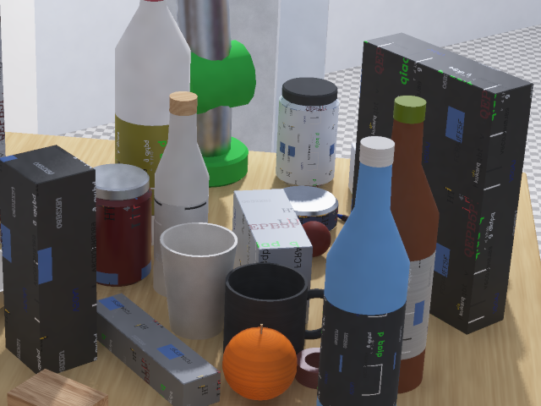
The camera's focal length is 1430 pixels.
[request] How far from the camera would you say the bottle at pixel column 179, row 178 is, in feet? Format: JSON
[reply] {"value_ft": 5.1}
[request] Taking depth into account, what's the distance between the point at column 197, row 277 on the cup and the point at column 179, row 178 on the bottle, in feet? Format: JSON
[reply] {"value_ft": 0.4}
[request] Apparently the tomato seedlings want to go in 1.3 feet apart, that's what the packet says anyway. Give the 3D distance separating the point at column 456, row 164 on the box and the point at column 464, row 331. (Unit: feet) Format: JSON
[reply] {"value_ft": 0.6}
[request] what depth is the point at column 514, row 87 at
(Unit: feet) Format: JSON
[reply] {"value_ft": 4.8}
